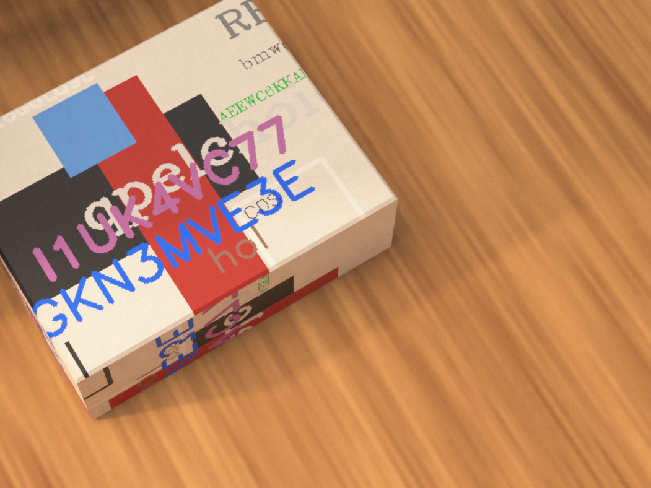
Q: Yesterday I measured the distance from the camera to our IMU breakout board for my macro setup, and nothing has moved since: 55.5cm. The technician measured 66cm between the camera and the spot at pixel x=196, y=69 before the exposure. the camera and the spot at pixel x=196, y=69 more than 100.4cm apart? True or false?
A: False.
